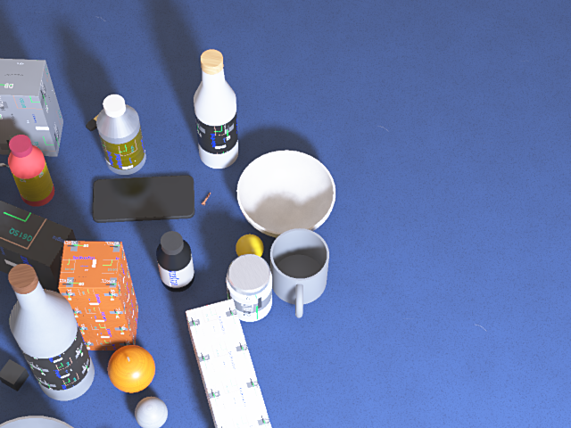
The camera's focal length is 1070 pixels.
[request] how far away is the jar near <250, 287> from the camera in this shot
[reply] 4.6 ft.
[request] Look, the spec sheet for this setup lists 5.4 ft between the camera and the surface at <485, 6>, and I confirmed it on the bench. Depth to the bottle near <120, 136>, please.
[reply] 4.6 ft.
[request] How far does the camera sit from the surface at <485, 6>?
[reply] 5.4 ft.
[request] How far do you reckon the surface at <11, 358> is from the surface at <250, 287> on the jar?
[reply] 1.1 ft.
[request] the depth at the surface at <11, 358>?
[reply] 4.4 ft.
